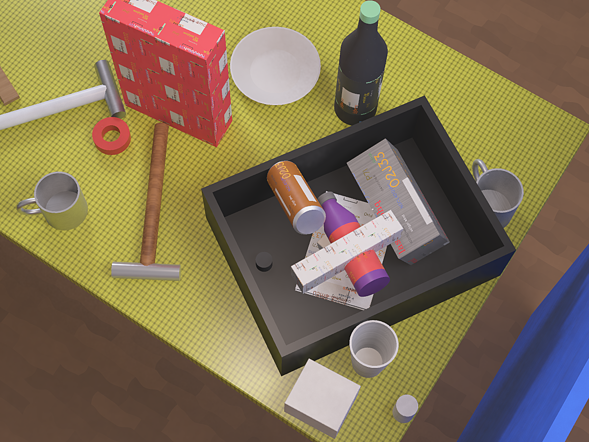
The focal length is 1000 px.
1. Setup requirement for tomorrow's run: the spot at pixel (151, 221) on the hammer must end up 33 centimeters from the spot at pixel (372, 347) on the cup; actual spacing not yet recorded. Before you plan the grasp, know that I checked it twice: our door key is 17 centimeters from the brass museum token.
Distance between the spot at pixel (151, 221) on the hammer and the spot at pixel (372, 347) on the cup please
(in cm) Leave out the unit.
42
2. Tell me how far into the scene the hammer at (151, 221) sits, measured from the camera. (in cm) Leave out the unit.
165
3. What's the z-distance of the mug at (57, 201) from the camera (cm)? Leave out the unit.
168
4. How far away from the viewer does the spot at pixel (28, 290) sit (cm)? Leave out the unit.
261
